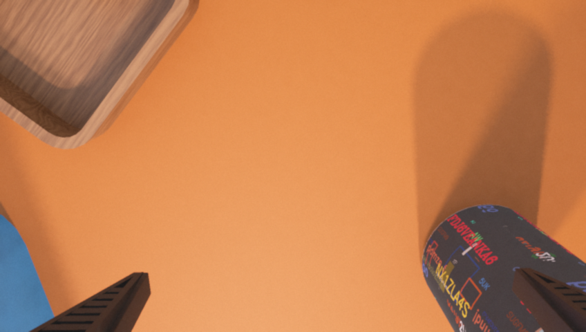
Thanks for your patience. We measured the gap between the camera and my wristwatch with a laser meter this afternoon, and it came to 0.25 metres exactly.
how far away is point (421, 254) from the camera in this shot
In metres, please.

About 0.27 metres

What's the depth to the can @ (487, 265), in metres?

About 0.21 metres

